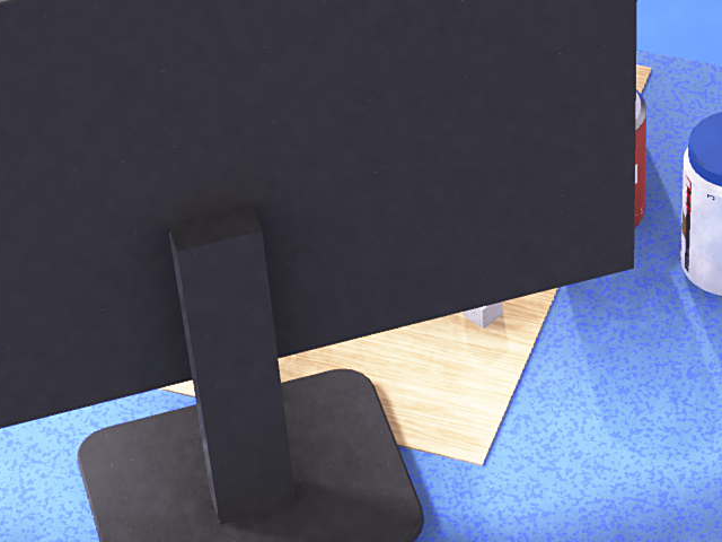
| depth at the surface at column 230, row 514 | 191 centimeters |
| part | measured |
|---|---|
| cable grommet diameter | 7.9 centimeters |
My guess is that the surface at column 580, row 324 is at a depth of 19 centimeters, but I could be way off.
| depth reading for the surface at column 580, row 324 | 204 centimeters |
